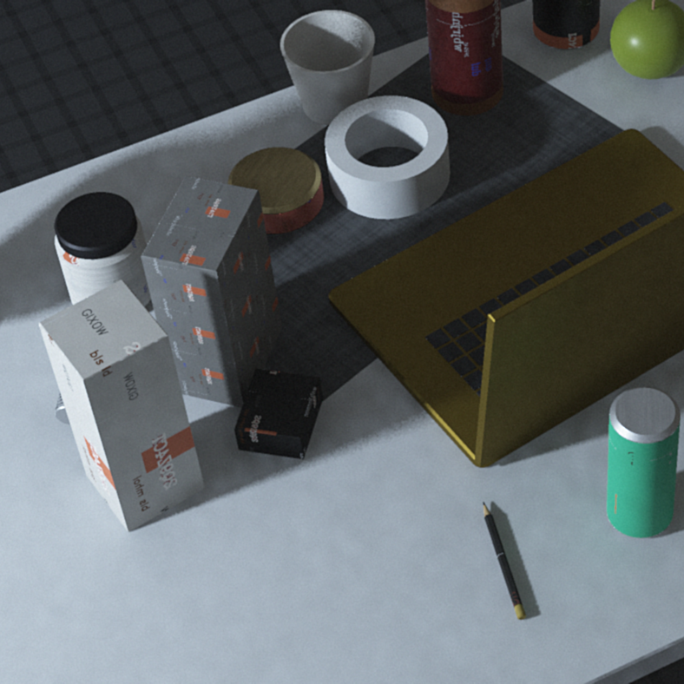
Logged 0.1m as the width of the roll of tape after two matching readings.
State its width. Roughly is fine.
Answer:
0.1m
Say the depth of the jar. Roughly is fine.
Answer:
1.5m
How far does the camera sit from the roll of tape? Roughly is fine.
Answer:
1.6m
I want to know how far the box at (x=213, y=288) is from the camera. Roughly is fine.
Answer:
1.4m
